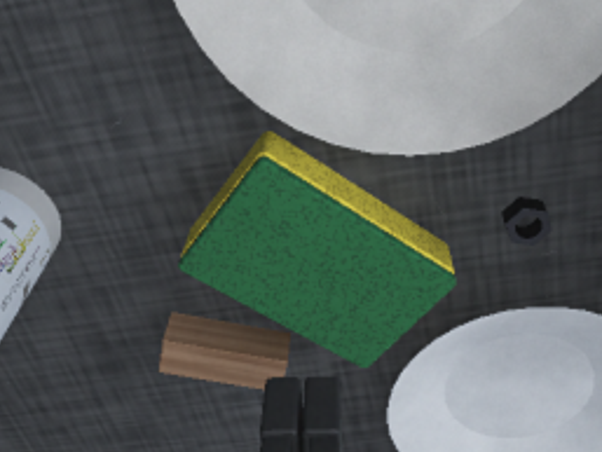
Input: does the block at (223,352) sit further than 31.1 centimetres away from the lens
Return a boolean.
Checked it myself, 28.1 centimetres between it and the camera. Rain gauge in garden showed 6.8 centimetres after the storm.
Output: false
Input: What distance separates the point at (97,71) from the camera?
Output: approximately 23.4 centimetres
